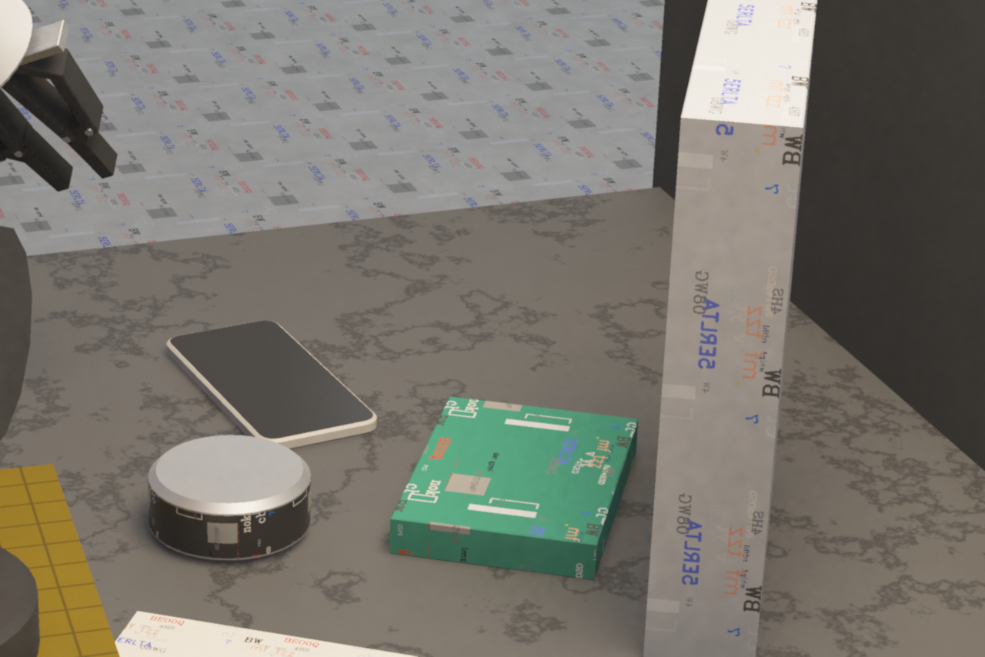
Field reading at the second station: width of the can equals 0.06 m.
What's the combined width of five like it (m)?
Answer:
0.3 m
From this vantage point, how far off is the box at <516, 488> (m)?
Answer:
1.02 m
